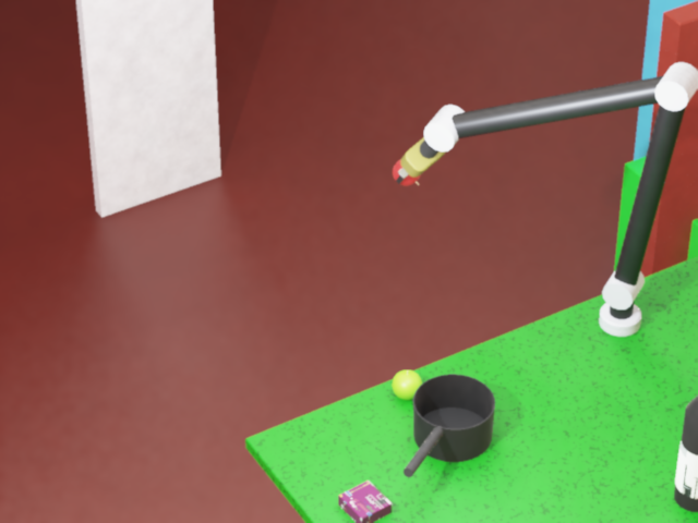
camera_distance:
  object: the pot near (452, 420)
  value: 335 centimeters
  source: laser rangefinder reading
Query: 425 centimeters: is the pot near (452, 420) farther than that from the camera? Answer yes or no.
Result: No
